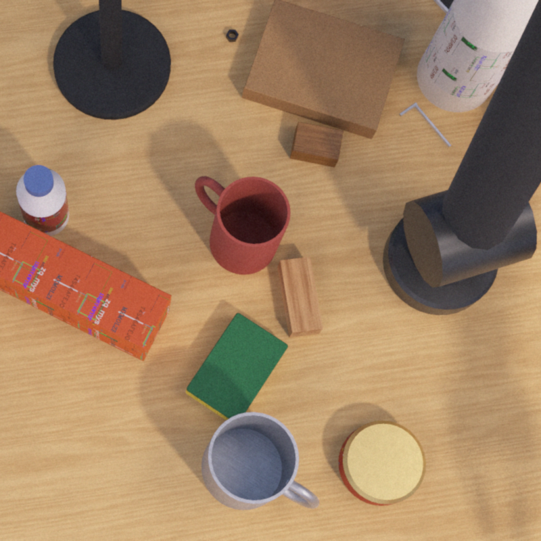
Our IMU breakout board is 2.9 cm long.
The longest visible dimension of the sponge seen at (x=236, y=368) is 10.2 cm.
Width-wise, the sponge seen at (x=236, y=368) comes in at 6.5 cm.
